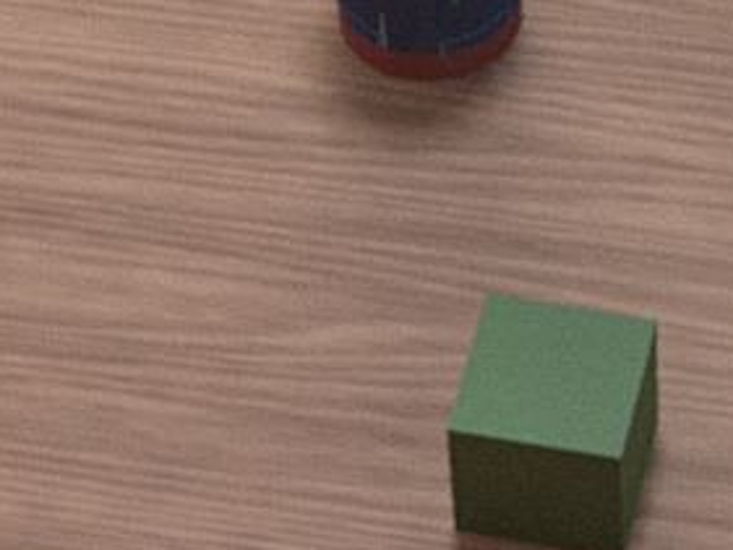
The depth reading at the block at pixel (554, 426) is 1.35 m.
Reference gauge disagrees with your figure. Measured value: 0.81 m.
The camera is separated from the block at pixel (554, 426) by 0.81 m.
